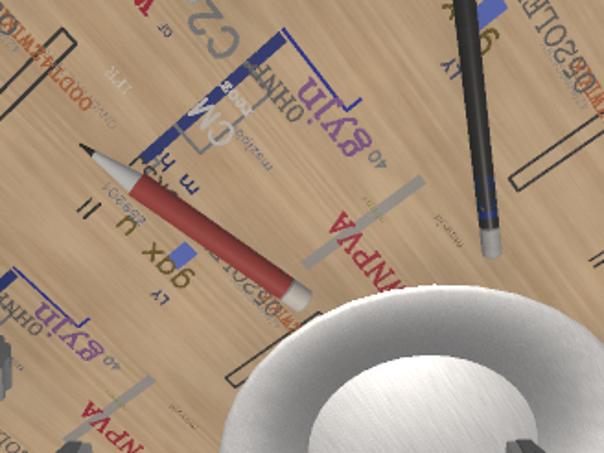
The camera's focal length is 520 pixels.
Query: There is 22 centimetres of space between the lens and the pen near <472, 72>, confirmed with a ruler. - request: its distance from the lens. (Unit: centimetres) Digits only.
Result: 22
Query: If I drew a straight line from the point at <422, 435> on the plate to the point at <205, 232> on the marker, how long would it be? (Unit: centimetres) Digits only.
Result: 16.5
